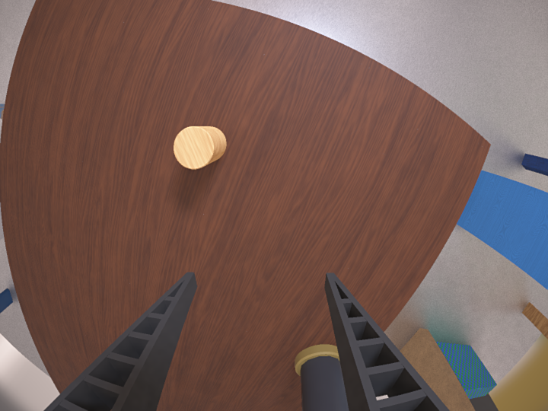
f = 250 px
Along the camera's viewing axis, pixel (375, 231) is 12 in out.
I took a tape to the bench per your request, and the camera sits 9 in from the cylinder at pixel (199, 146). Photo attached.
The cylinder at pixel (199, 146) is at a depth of 9 in.
